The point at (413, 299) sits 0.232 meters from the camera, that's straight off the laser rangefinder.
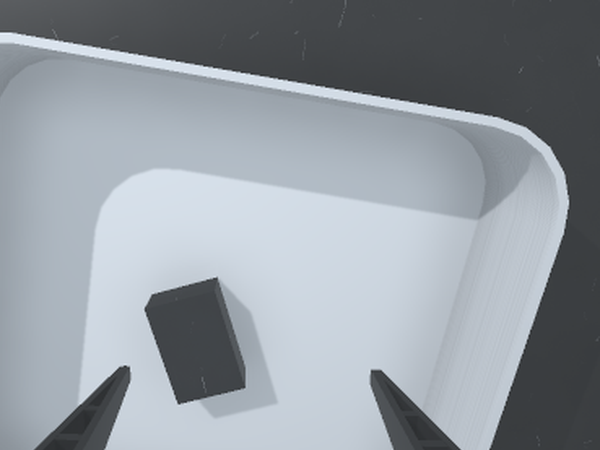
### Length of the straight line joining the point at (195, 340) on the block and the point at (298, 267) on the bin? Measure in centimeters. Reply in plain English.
Straight line: 5.6 cm.

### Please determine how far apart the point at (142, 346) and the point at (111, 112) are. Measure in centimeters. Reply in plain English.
Straight line: 10.8 cm.

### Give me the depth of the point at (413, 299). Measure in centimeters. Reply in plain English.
23.2 cm from the camera.

